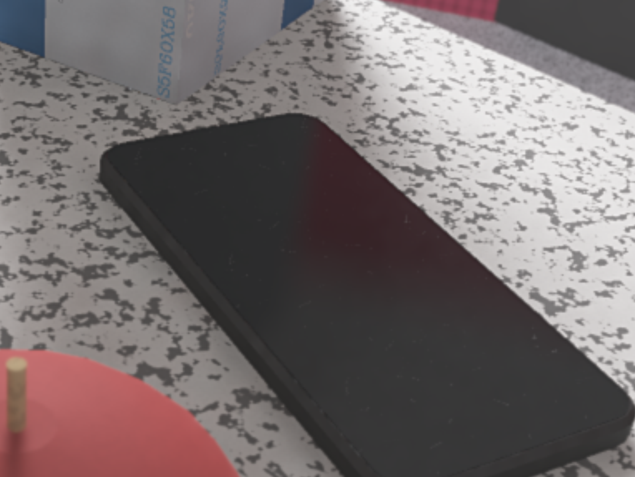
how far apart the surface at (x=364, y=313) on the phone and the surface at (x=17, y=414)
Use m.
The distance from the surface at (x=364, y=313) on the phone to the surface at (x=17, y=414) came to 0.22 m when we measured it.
I get 0.22 m.

